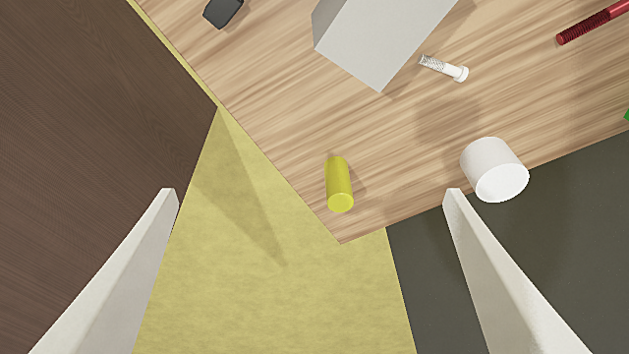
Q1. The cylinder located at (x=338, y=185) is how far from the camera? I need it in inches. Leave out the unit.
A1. 12

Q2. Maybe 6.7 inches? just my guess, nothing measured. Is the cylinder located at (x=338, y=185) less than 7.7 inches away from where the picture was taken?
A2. nope

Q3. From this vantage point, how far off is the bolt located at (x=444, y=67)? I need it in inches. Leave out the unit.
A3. 10.9

